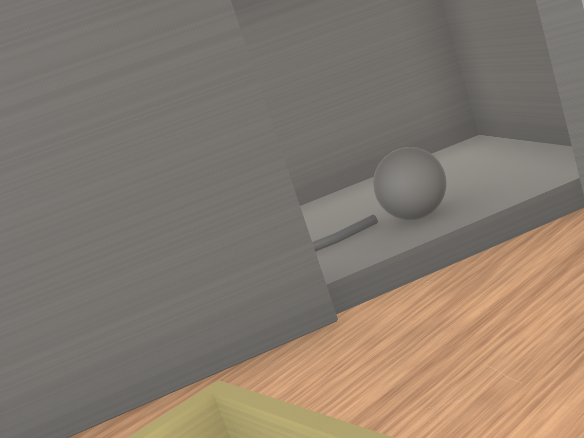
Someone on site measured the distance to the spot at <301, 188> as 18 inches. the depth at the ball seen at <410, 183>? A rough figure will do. 14 inches
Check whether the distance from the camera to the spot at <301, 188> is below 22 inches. yes
